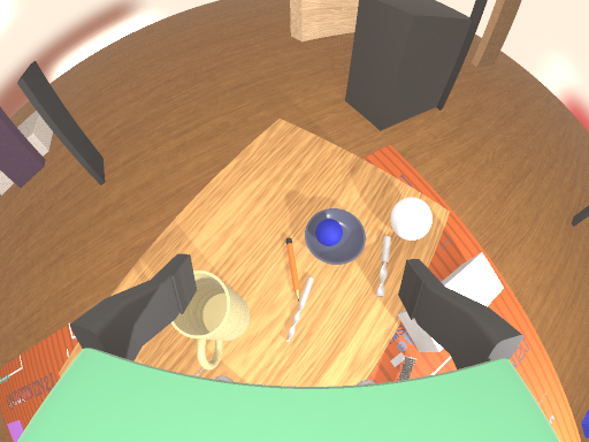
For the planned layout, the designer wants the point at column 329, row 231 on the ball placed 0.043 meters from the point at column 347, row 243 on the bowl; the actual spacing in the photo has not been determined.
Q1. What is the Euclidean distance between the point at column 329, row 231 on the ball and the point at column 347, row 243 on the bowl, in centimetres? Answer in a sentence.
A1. The direct distance between the point at column 329, row 231 on the ball and the point at column 347, row 243 on the bowl works out to 5.2 cm.

